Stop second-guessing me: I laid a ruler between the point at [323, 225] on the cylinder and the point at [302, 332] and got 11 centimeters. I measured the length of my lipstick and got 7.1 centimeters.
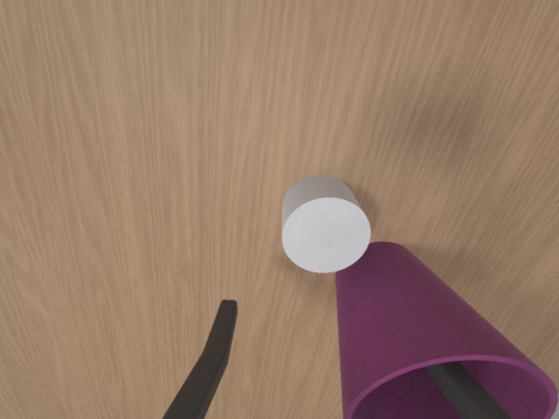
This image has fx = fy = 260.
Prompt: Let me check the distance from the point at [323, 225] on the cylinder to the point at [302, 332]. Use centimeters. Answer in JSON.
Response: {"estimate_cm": 11}

